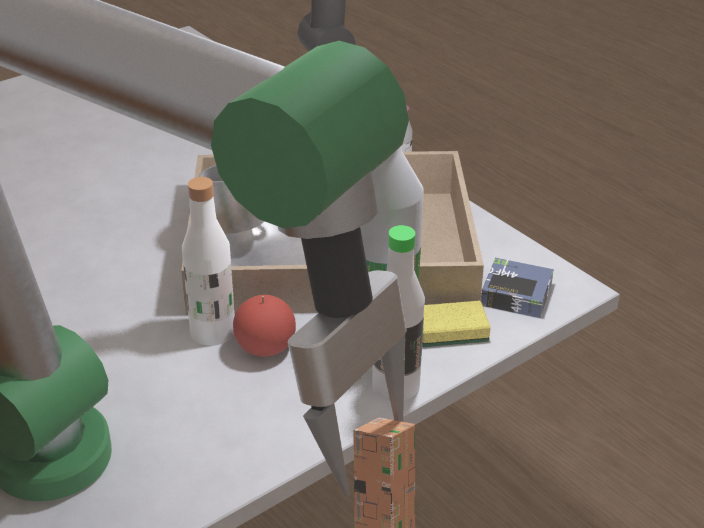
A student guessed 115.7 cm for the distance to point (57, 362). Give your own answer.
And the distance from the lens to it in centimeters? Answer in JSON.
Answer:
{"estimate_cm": 120.7}
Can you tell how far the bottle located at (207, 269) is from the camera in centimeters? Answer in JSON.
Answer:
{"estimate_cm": 139.5}
